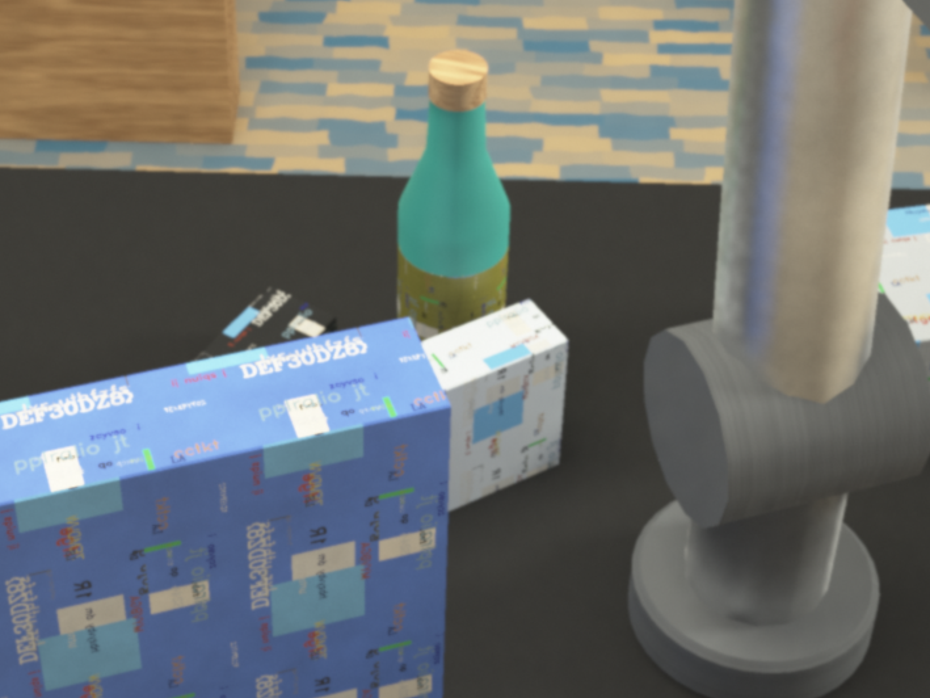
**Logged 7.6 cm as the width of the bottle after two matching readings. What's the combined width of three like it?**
22.8 cm

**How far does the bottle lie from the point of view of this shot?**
154.2 cm

